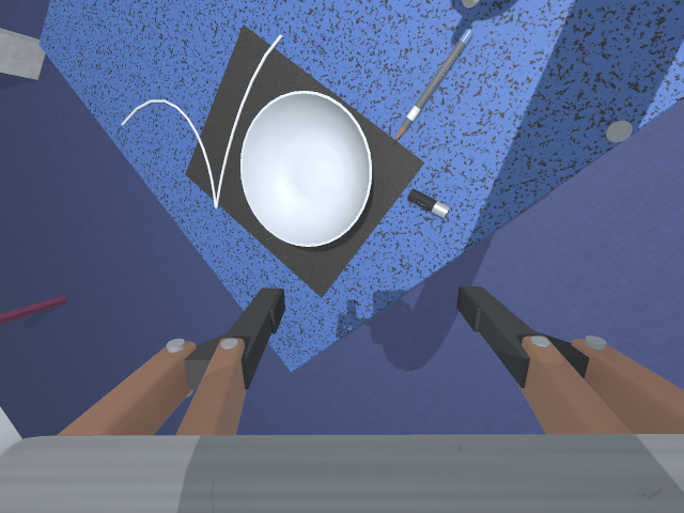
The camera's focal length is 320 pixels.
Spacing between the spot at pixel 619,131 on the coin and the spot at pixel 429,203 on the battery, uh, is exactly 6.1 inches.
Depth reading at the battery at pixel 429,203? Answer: 12.4 inches
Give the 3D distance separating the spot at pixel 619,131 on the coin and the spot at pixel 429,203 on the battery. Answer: 6.1 inches
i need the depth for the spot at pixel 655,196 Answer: 28 inches
